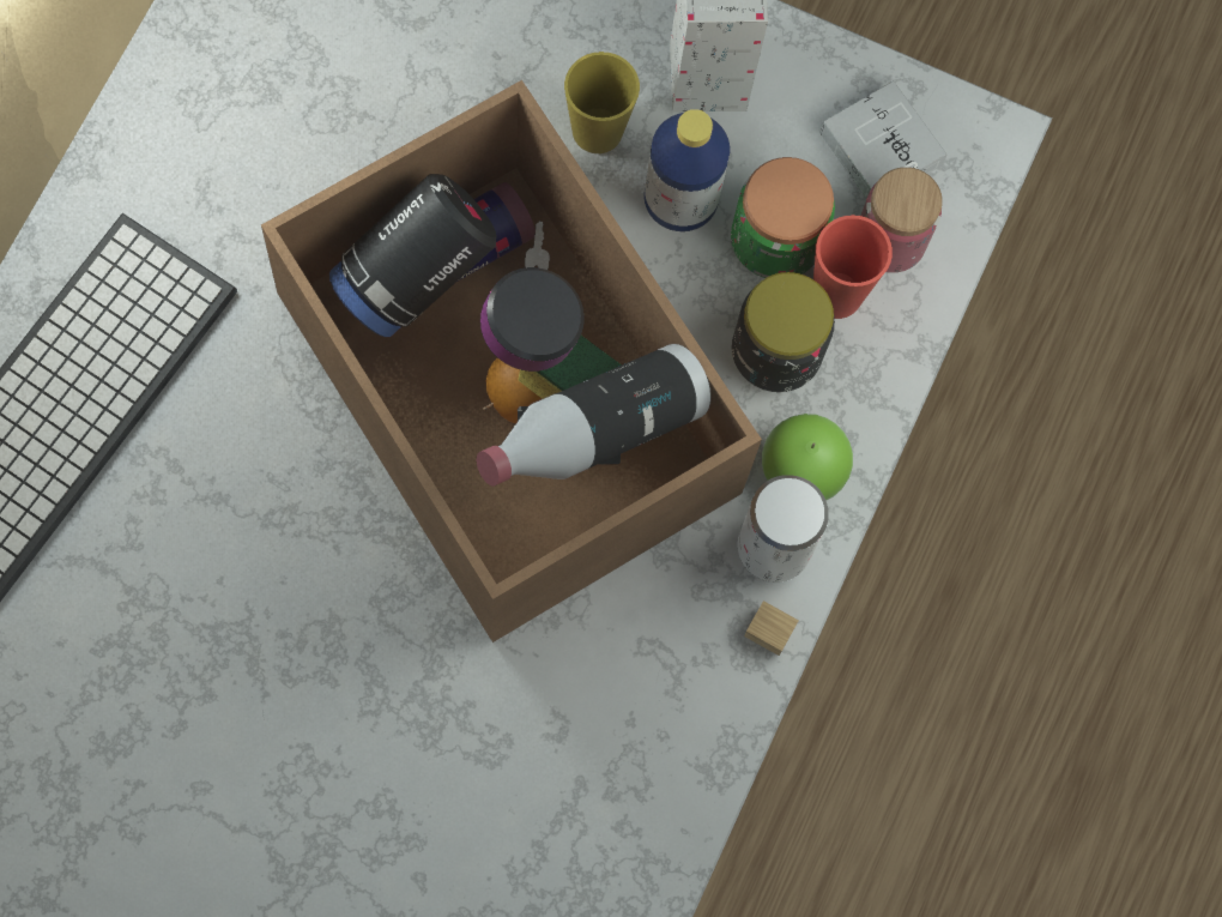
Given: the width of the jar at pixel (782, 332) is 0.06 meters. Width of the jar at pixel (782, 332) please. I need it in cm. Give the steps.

Actual size ≈ 6.0 cm (from the question)
No estimate is needed, so the answer is 6.0 cm.
